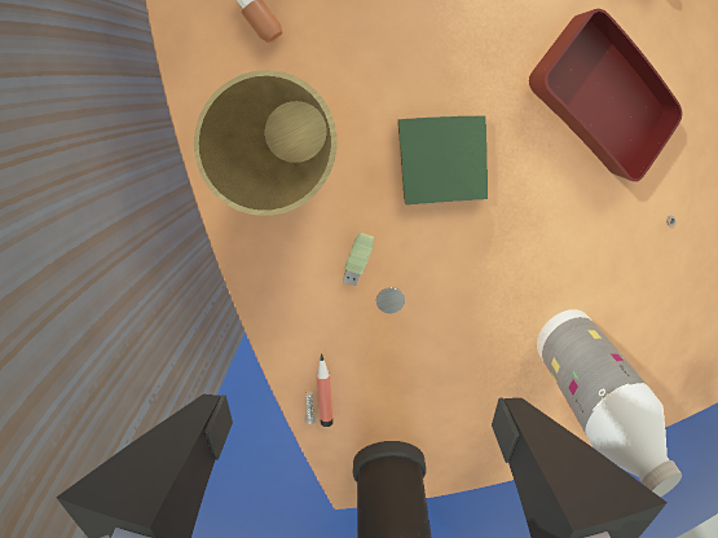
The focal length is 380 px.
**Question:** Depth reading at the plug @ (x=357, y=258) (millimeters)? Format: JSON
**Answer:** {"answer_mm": 308}

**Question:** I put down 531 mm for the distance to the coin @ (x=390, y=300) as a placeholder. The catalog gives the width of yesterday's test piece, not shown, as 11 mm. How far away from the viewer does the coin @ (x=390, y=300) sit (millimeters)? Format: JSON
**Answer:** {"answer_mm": 330}

